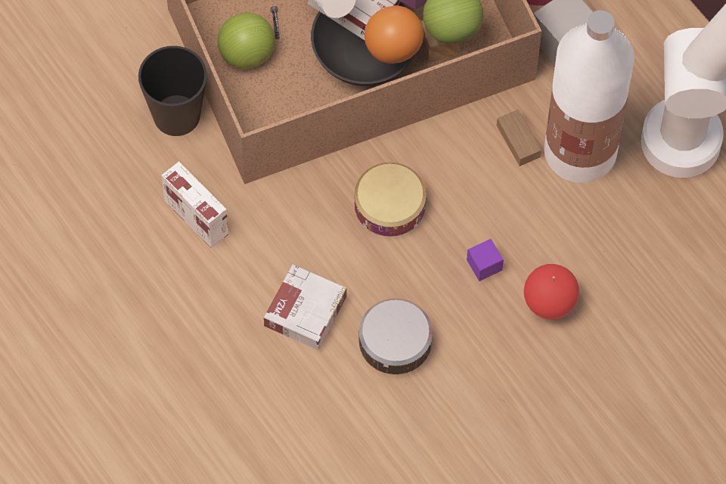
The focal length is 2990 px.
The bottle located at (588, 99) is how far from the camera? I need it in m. 3.39 m
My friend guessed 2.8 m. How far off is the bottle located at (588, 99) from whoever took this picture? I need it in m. 3.39 m
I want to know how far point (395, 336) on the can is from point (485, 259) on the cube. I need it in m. 0.14 m
